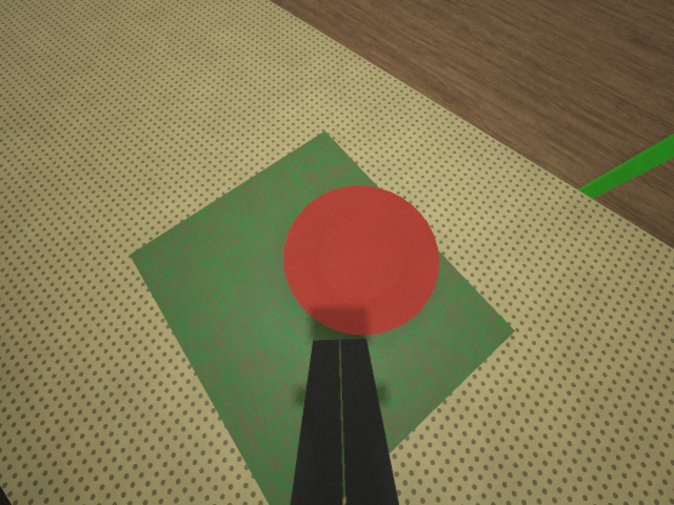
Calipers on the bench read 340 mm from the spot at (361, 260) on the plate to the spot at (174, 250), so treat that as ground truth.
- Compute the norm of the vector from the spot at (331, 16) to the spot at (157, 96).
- It comes to 2542 mm.
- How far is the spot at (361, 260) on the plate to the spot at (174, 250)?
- The stated value is 340 mm.
